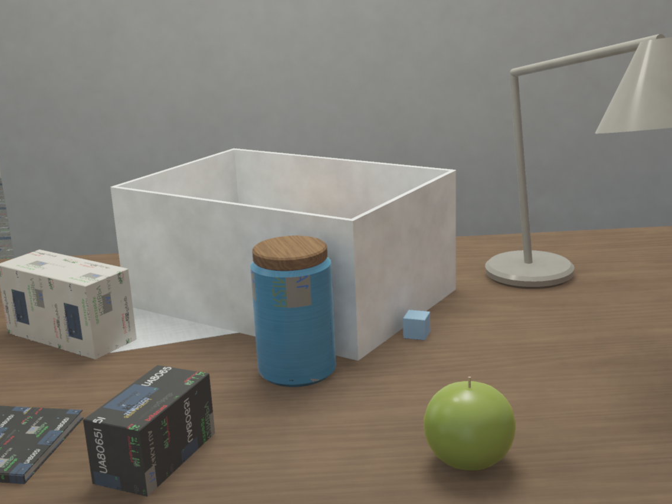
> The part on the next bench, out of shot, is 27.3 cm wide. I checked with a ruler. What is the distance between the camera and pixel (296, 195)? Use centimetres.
135.6
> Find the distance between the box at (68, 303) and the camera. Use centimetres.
108.2
